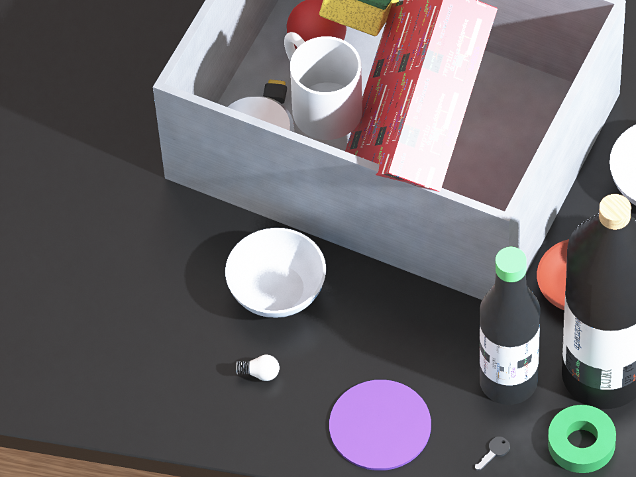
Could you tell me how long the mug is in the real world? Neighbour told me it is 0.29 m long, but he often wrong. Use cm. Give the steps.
Distance from the camera ≈ 358.1 cm
Edge pixels: (320, 37), (332, 139)
Span in the image = √((332 - 320)² + (139 - 37)²) = 103 px
Focal length ≈ 3470 px
Actual span = distance from the camera × span in the image / focal length = 358.1 × 103 / 3470 = 10.6 cm
